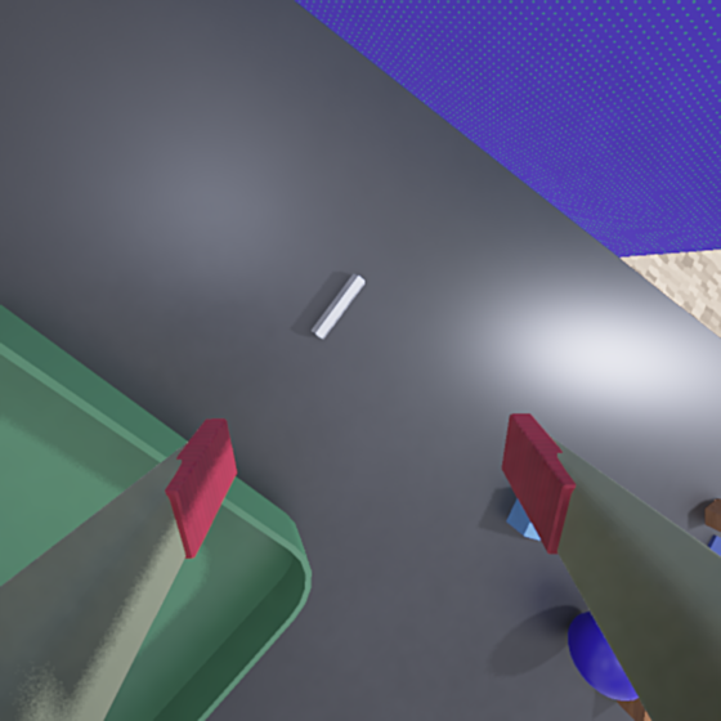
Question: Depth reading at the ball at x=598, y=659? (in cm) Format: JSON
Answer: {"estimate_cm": 32.3}

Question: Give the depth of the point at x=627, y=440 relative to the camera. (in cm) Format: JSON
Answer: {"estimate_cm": 35}

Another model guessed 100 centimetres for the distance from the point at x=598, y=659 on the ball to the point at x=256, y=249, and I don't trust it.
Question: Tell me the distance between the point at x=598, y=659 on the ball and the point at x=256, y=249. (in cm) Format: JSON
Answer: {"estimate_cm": 44.8}

